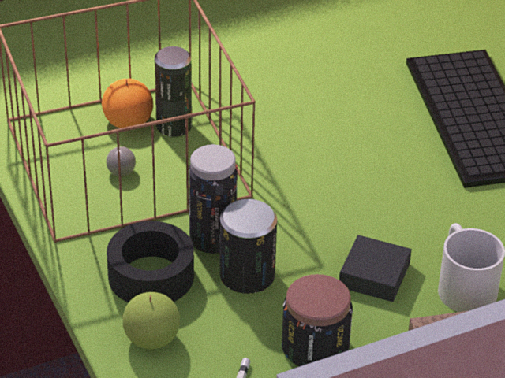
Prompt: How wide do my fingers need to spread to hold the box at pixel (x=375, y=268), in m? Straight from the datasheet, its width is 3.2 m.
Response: Roughly 0.08 m. The 3.2 m figure must have the wrong number or unit.

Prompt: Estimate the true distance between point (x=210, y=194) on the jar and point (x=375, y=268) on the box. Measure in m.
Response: around 0.24 m

